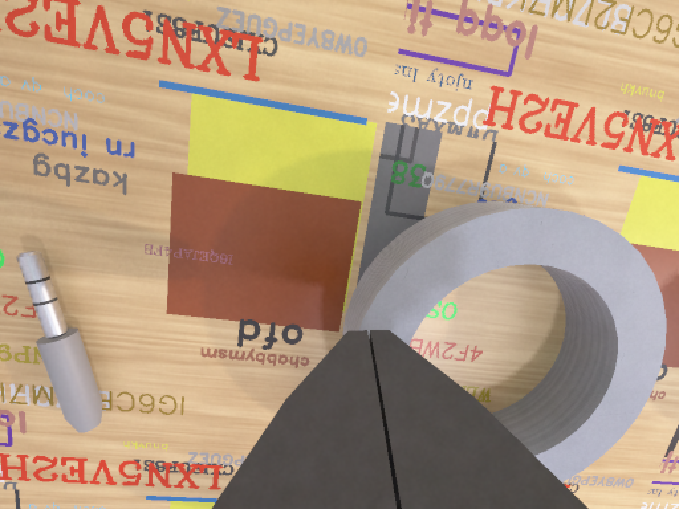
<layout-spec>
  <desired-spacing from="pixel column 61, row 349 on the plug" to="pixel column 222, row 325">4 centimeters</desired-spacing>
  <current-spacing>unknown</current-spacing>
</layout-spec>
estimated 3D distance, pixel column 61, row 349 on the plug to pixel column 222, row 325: 5 centimeters
